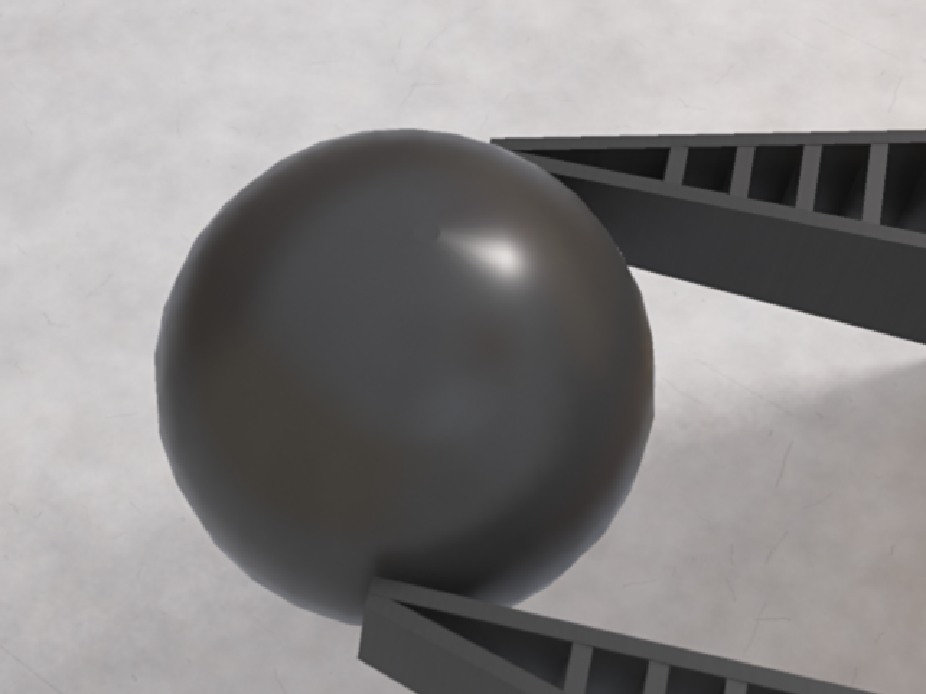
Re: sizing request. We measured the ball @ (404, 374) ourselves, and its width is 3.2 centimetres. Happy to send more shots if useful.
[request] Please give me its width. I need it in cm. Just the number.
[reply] 3.2
